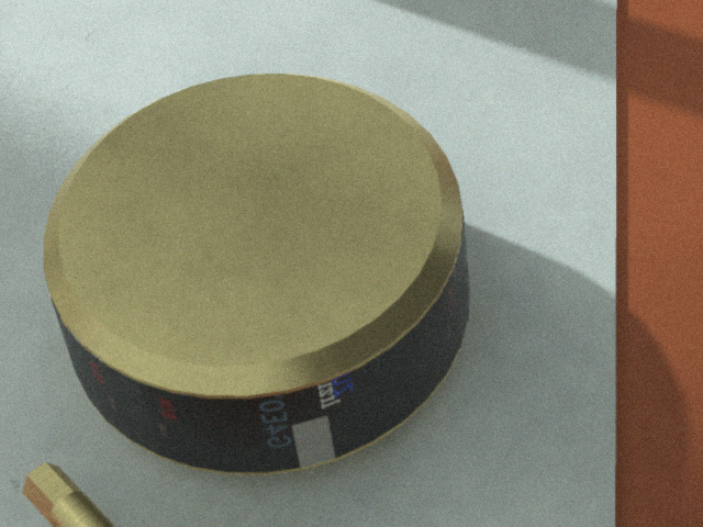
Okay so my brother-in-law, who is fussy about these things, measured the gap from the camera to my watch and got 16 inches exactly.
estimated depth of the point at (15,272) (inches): 18
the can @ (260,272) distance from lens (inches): 16
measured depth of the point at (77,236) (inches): 17
